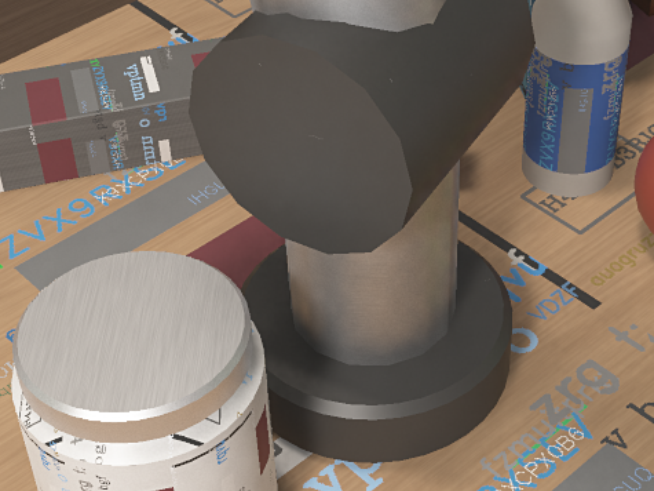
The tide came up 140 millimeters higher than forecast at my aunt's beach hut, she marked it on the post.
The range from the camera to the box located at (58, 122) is 703 millimeters.
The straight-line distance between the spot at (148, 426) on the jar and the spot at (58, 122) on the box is 273 millimeters.
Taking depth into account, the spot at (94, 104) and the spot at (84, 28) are 134 millimeters apart.
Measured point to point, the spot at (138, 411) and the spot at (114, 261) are 74 millimeters apart.
